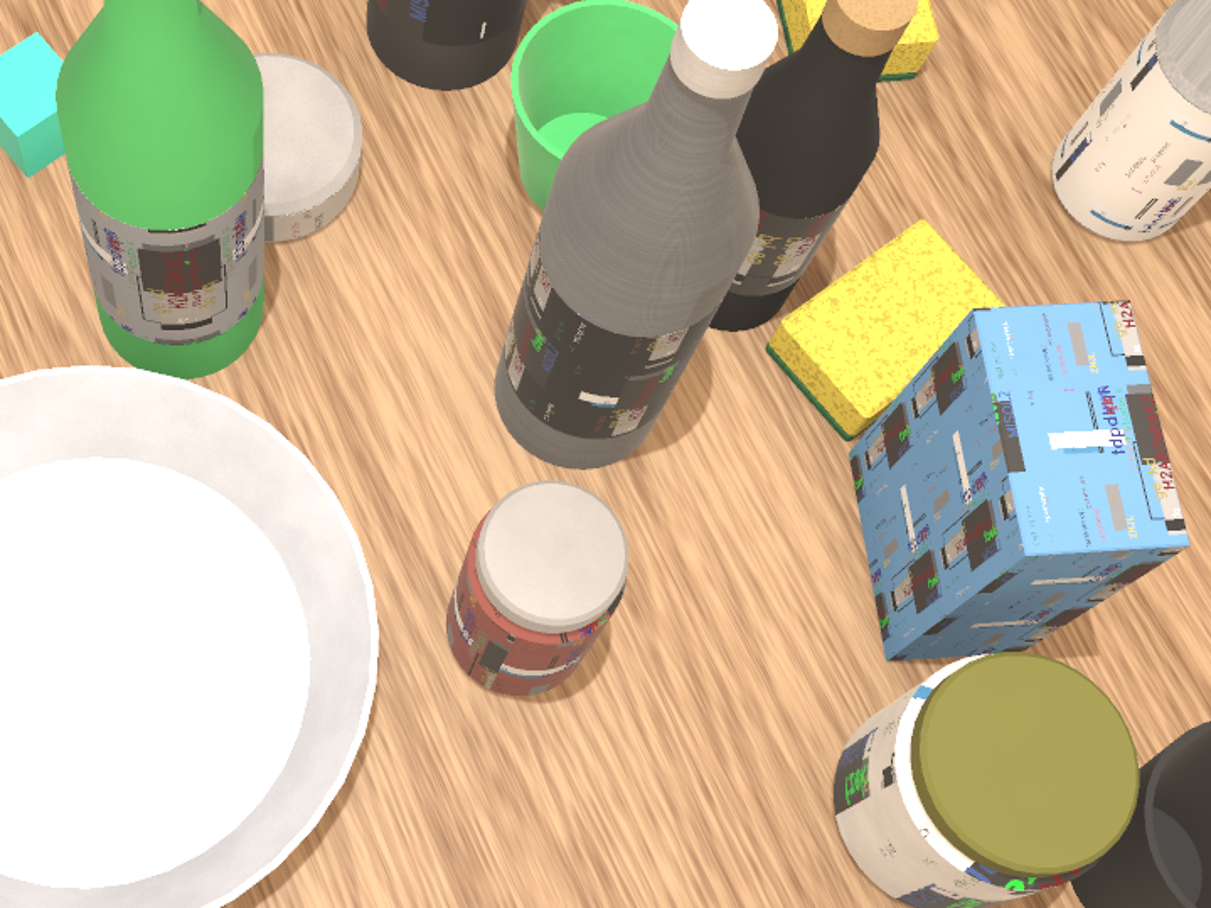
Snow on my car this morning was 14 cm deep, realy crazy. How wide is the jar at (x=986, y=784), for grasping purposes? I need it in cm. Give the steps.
Depth ≈ 69.6 cm
Edges: (947, 667), (1022, 894)
Size in pixels = sqrt((1022 - 947)^2 + (894 - 667)^2) = 239 px
Focal length ≈ 1860 px
Physical size = depth * size in pixels / focal length = 69.6 * 239 / 1860 = 8.9 cm
